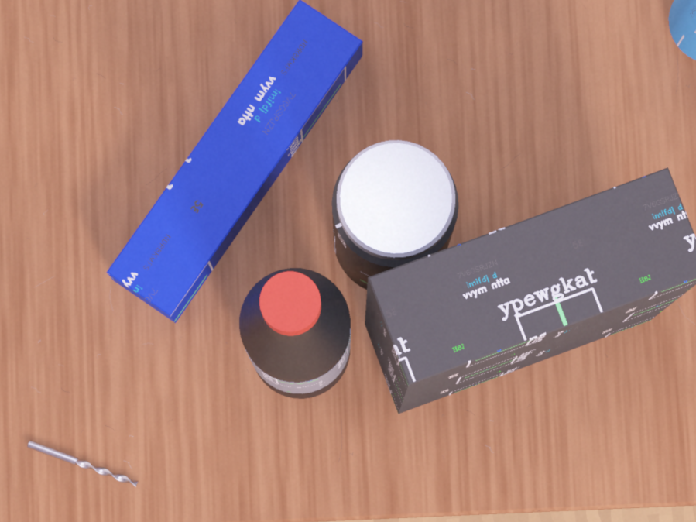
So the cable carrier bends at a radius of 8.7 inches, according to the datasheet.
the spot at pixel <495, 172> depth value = 49.2 inches
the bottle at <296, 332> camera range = 39.8 inches
